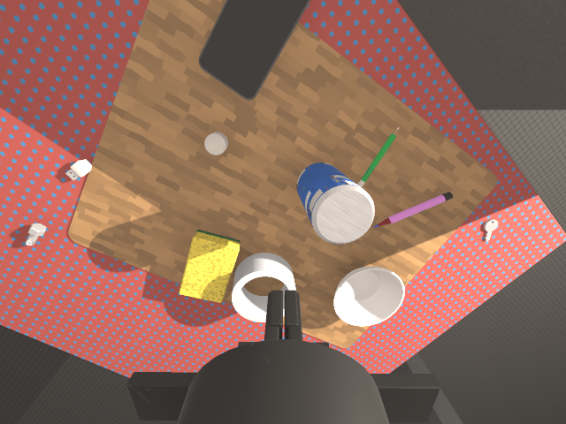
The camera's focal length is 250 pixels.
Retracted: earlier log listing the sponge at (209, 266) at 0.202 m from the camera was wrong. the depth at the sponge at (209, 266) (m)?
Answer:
0.371 m
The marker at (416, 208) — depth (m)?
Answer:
0.384 m
